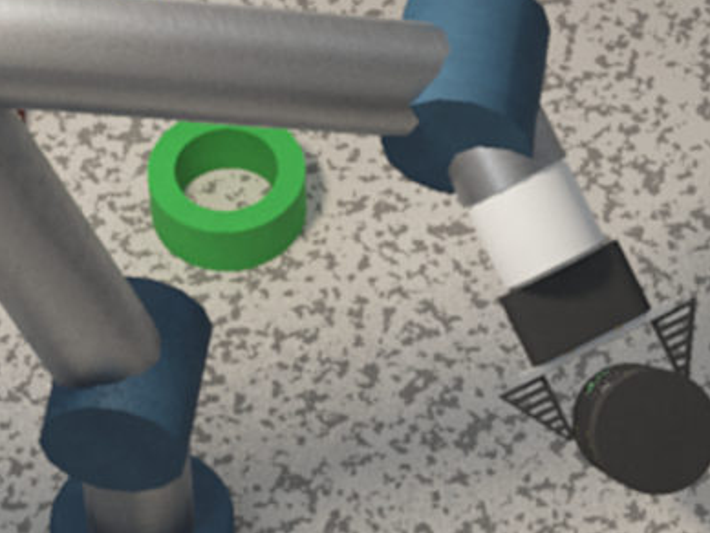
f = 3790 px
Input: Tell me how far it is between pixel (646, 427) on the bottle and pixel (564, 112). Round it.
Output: Around 0.6 meters, point to point.
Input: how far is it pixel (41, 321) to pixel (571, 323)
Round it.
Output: It comes to 0.3 meters.
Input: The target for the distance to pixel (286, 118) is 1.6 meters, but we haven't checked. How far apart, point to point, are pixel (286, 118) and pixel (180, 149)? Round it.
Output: It comes to 0.5 meters.
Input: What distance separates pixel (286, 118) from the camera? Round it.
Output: 2.3 meters.
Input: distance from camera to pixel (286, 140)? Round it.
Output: 2.8 meters, roughly.
